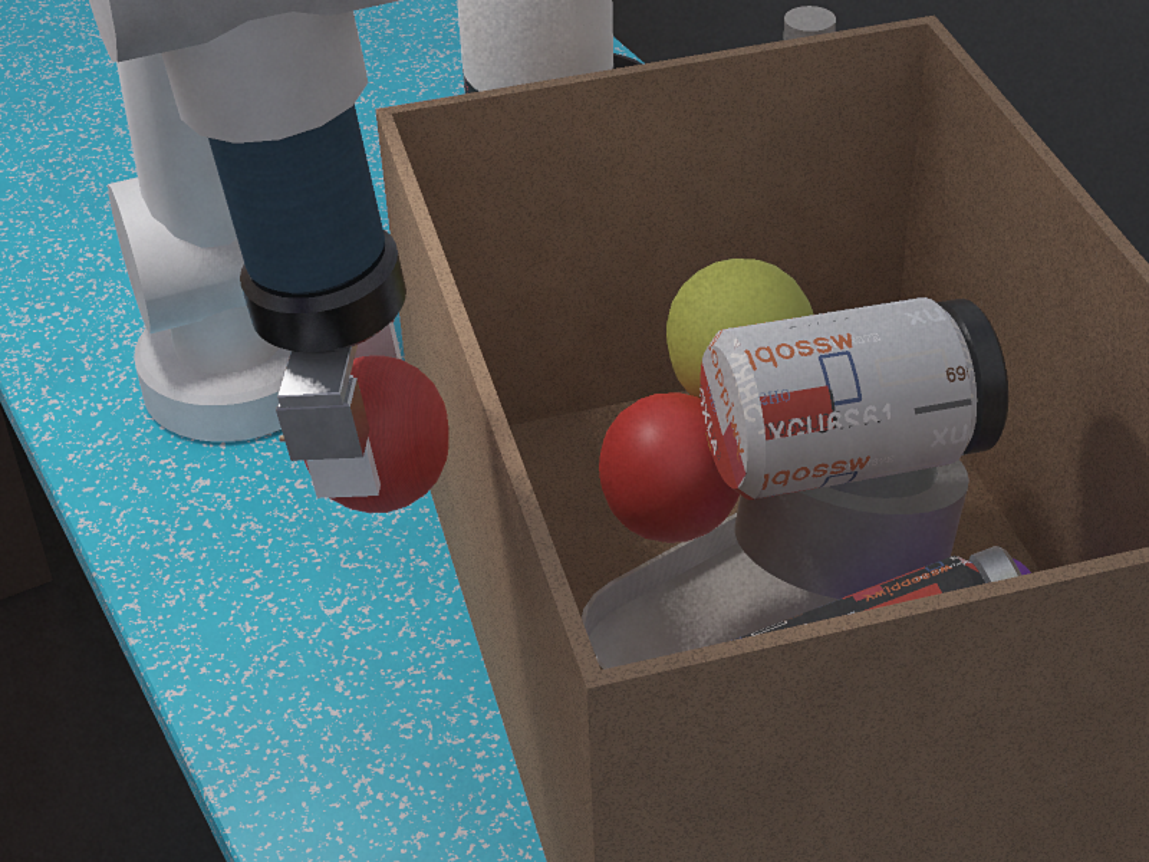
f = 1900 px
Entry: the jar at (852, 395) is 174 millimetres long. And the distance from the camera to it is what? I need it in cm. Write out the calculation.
Physical size ≈ 17.4 cm (your figure)
Edges: (704, 419), (1005, 371)
Size in the image = √((1005 − 704)² + (419 − 371)²) = 305 px
Distance = focal length × physical size / size in the image = 1900 × 17.4 / 305 = 108.4 cm
